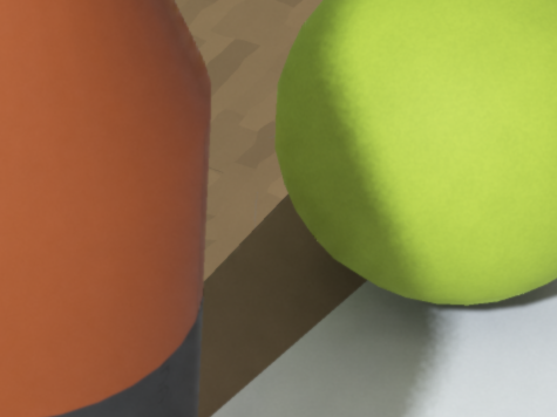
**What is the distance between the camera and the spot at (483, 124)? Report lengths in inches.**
44.2 inches.

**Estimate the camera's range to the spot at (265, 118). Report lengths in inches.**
93.6 inches.

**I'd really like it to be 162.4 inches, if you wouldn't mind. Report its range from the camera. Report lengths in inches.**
93.6 inches.

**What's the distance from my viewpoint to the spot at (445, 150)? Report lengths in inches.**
44.2 inches.

